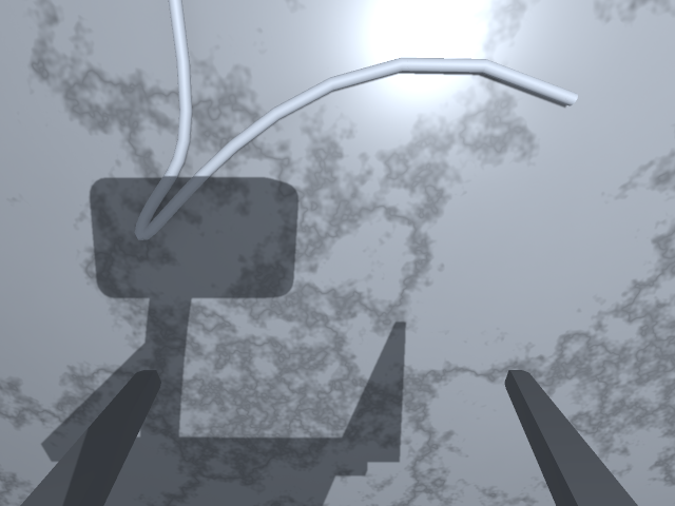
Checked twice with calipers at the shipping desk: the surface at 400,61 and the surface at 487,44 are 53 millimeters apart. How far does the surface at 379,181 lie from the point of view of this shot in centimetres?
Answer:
24.1 cm.
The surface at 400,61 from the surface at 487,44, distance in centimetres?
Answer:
5.3 cm.
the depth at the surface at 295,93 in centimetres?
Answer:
22.2 cm.
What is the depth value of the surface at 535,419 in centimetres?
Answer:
12.6 cm.
